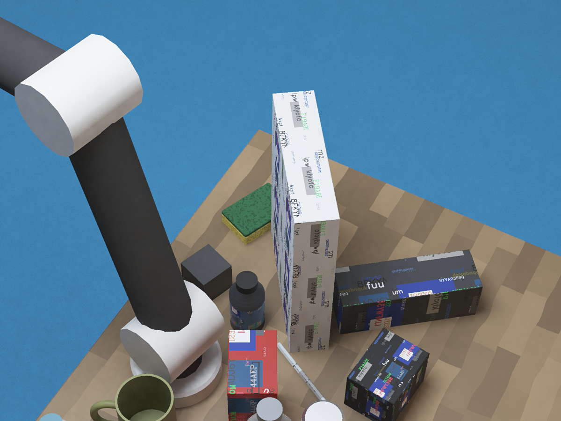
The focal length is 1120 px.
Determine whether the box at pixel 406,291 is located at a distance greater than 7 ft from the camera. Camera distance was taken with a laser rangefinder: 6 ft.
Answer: No
